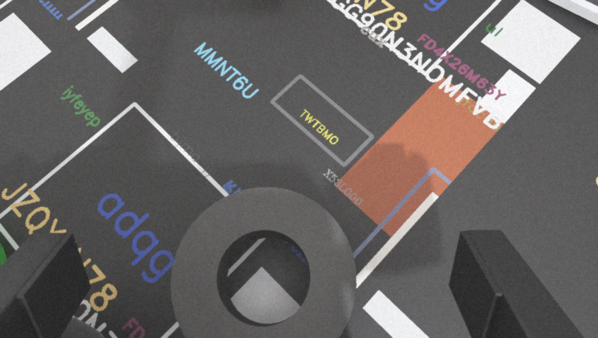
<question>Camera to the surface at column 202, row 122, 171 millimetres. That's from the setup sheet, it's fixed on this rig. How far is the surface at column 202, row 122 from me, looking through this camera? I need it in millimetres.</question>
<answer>171 millimetres</answer>
